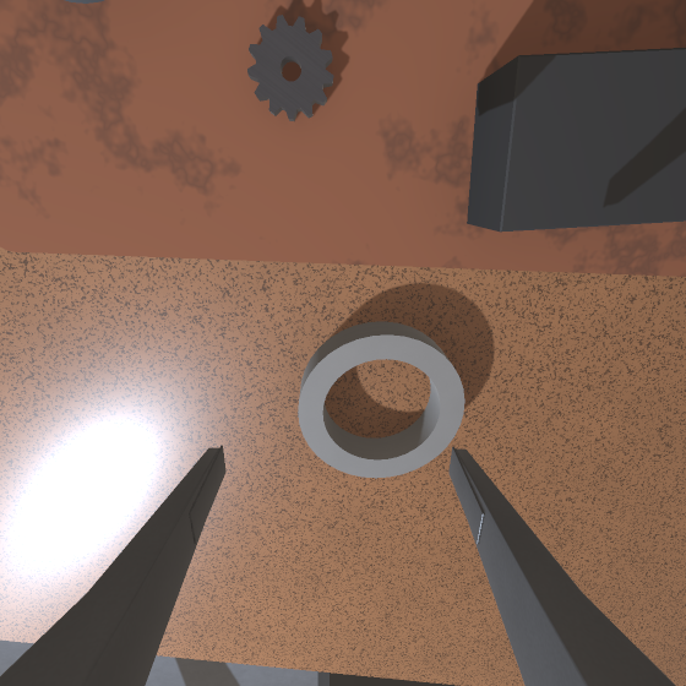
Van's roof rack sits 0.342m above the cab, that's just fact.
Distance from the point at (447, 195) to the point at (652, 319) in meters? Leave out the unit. 0.166
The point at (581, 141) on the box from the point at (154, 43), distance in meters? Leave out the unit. 0.205
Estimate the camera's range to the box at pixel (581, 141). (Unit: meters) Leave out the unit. 0.164
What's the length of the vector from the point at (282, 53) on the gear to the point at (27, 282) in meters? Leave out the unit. 0.195
